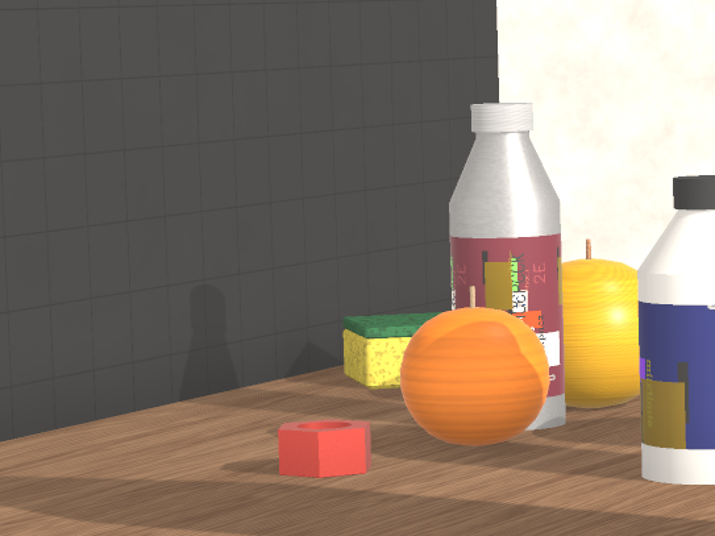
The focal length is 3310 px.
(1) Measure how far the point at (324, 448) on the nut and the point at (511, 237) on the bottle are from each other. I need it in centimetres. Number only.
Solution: 18
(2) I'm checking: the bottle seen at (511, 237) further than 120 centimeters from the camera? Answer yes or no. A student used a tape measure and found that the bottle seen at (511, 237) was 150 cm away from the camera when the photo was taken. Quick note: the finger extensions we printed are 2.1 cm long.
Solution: yes
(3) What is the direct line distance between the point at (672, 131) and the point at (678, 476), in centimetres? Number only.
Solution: 266
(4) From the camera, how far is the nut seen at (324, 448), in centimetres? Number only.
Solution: 137
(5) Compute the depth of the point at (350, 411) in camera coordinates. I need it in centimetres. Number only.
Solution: 160
